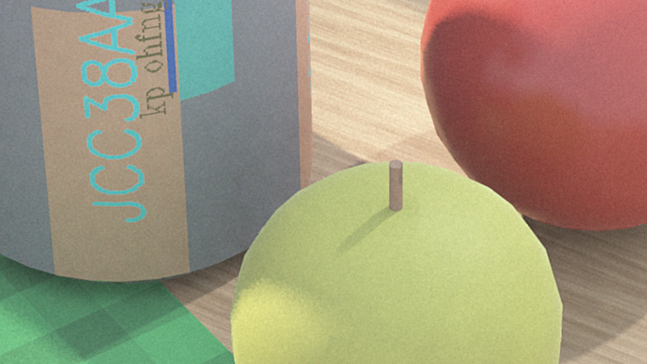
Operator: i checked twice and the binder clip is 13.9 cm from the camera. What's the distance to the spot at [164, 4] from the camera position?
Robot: 62.4 cm.
